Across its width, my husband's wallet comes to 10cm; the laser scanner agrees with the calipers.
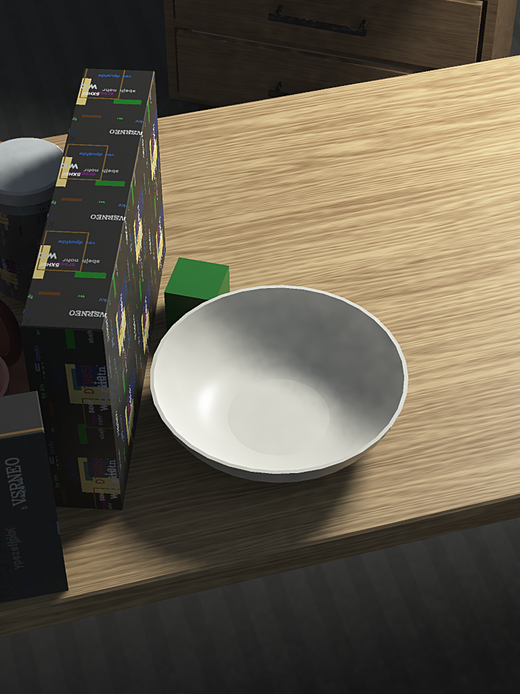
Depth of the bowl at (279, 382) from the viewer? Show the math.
Real span ≈ 19.4 cm
Opposite edges: (150, 383), (407, 383)
Apparent span = 407 − 150 = 257 px
Focal length ≈ 1580 px
Distance = focal length × real span ÷ apparent span = 1580 × 19.4 ÷ 257 = 119.3 cm
